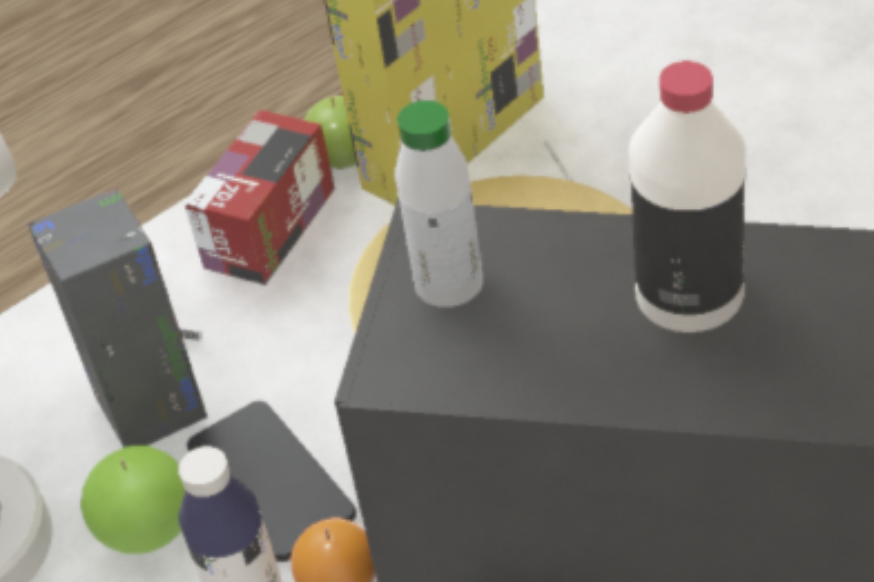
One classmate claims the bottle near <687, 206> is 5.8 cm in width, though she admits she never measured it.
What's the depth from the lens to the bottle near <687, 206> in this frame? Roughly 100.6 cm from the viewpoint.
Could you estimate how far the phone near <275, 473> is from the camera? 132.6 cm from the camera.
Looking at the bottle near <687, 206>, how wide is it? My estimate is 6.4 cm.
